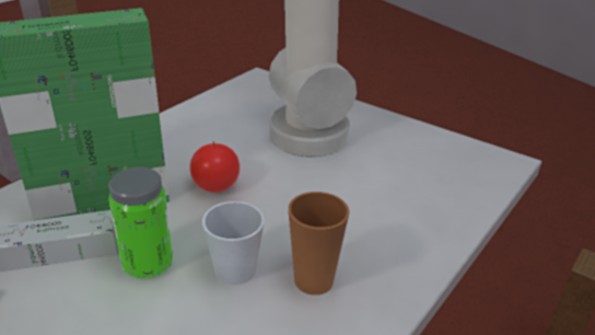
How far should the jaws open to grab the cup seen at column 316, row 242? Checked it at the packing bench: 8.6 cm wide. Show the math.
True span: about 8.6 cm (given)
No estimate is needed, so the answer is 8.6 cm.
